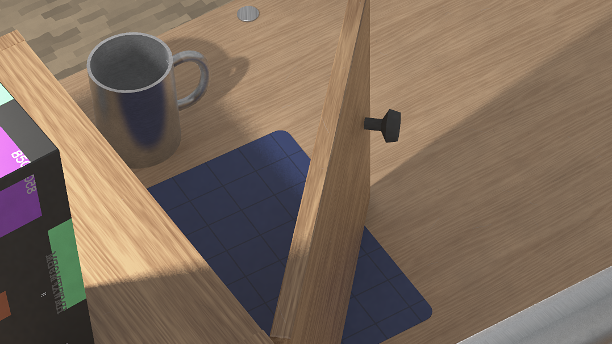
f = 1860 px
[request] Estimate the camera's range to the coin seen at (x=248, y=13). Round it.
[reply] 1.79 metres
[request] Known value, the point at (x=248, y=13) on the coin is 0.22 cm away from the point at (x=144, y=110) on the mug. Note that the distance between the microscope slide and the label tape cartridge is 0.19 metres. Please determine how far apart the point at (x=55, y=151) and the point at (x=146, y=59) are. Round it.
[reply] 0.61 metres
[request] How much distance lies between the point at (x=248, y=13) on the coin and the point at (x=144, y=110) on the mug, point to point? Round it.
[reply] About 0.22 metres, going by the photo. Is 0.22 cm a typo?
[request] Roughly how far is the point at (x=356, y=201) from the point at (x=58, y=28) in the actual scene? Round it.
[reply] 1.42 metres
